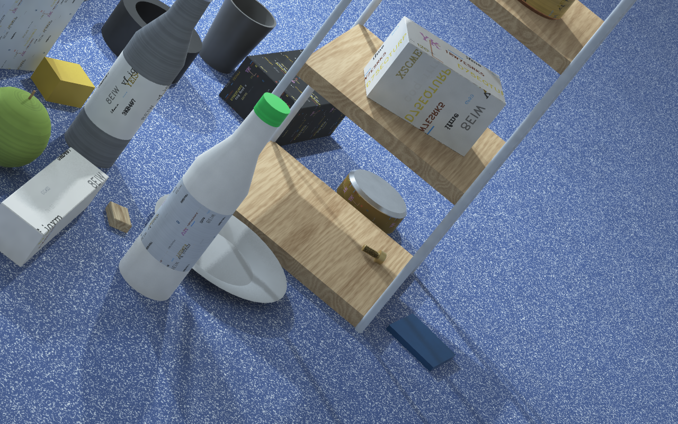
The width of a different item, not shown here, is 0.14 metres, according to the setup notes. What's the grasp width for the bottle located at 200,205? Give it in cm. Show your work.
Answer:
Depth ≈ 193.2 cm
Endpoints: (183, 176), (233, 213)
Span in the image = √((233 - 183)² + (213 - 176)²) = 62 px
Focal length ≈ 2030 px
True span = depth · span in the image / focal length = 193.2 · 62 / 2030 = 5.9 cm
